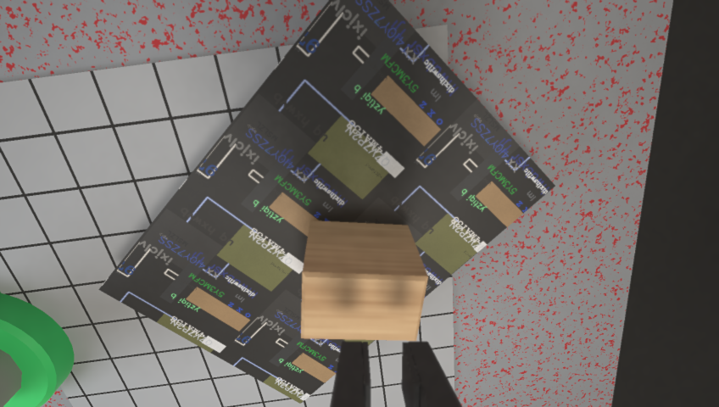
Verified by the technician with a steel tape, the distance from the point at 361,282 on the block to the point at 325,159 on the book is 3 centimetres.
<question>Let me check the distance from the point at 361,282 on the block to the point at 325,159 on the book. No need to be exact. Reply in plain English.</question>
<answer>It comes to 3 centimetres.</answer>
